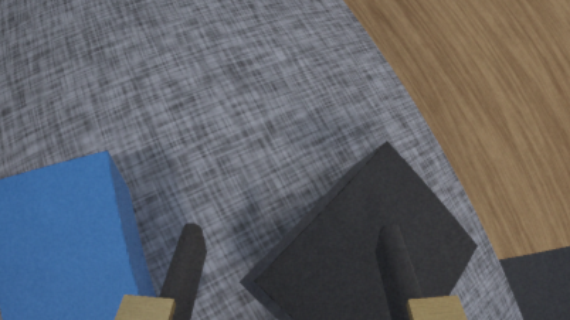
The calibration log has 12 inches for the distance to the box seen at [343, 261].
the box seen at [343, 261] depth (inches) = 12
